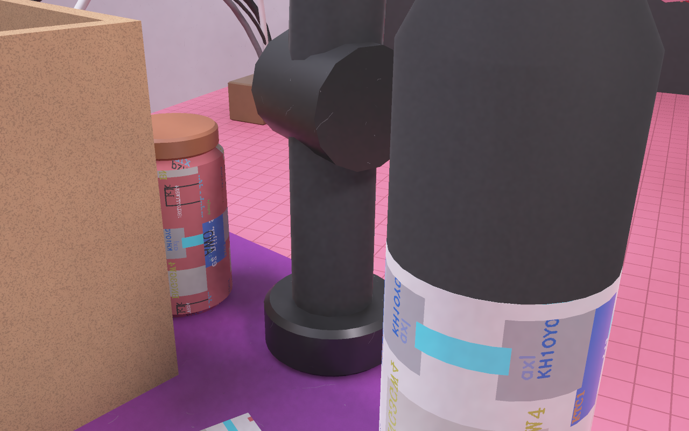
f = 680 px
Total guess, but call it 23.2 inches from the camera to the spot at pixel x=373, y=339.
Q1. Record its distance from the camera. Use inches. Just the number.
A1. 16.9

